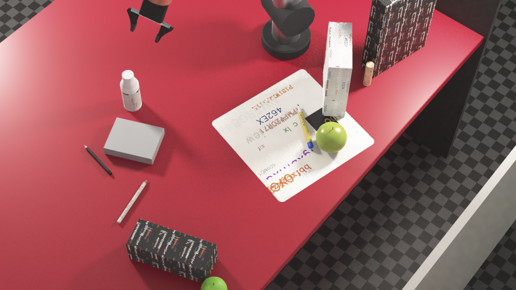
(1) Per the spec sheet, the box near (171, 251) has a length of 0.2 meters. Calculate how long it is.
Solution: 0.2 meters
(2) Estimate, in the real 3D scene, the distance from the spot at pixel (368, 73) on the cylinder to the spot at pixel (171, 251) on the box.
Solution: 0.7 meters
